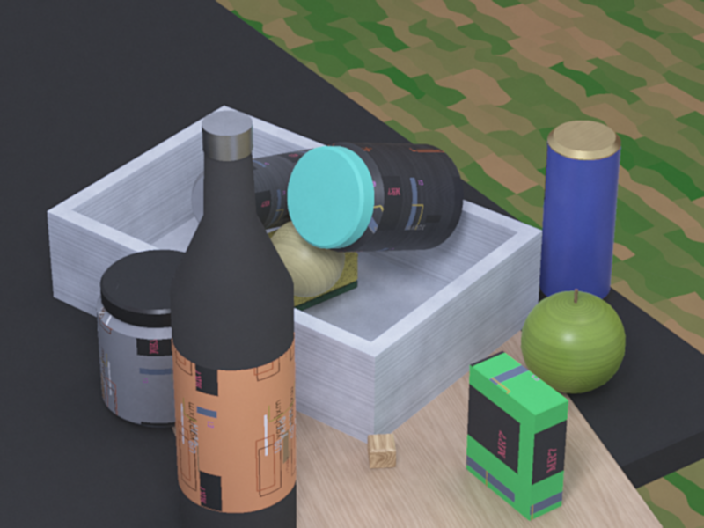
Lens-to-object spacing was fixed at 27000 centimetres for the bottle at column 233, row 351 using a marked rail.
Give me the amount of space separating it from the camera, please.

I think there's been a mix-up: it looks like 144 centimetres, not 27000 centimetres.

